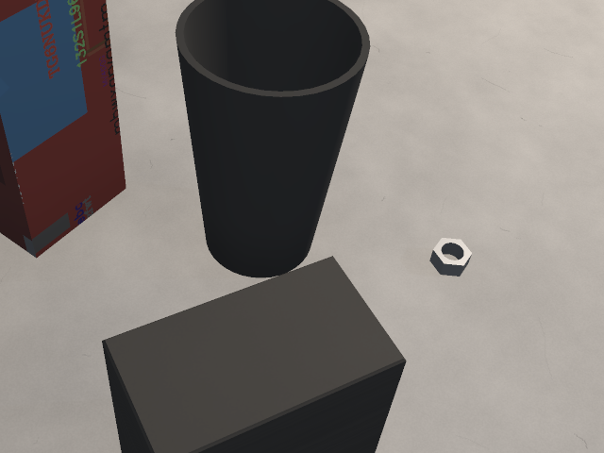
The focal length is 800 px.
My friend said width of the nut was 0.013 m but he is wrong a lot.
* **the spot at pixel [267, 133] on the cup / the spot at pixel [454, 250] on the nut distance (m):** 0.135
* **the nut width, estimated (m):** 0.017
